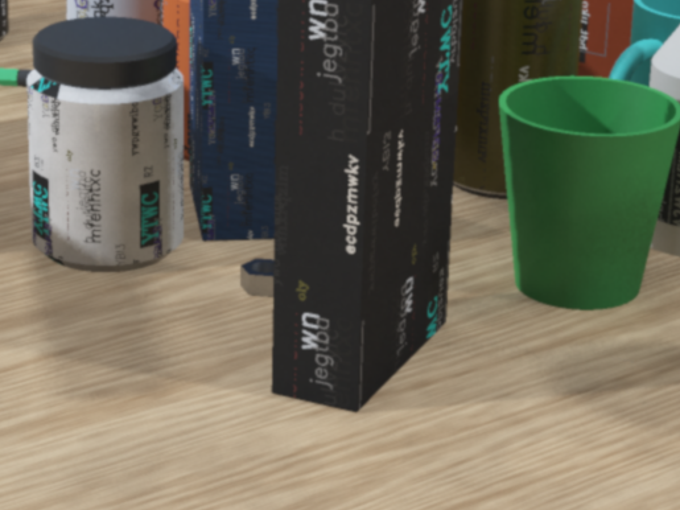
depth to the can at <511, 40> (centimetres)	106.8
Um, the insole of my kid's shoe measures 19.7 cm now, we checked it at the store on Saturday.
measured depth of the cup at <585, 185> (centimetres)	95
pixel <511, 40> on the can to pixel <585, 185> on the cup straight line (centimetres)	14.1
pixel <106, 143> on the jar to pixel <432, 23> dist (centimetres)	17.5
